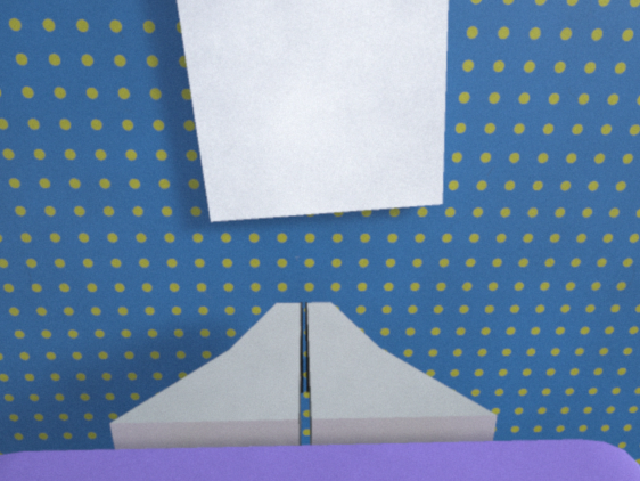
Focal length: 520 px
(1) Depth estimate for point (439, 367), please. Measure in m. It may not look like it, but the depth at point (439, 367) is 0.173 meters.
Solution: The camera is 0.173 meters from point (439, 367).
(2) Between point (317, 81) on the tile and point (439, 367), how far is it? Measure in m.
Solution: 0.101 meters
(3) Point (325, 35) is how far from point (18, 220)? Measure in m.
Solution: Straight line: 0.099 meters.
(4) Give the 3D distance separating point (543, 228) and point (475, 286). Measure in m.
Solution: Straight line: 0.026 meters.
